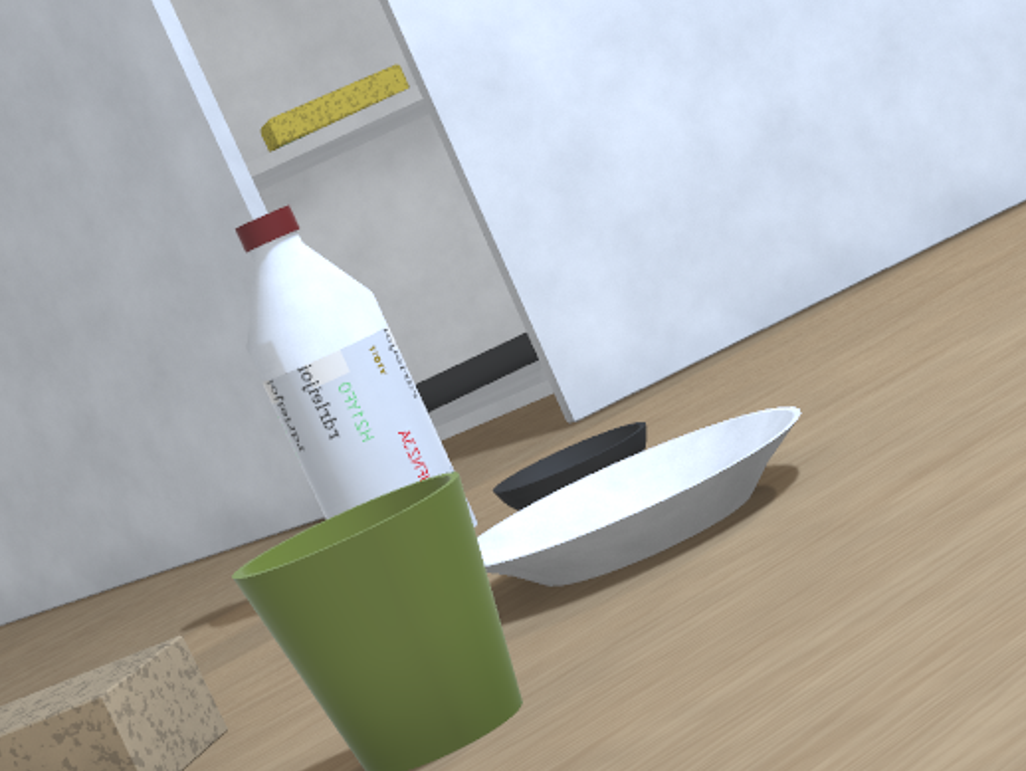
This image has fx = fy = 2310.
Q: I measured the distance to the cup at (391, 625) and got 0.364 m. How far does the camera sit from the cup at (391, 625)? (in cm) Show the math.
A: Depth ≈ 36.4 cm, as given
There's nothing to calculate: the depth is 36.4 cm.
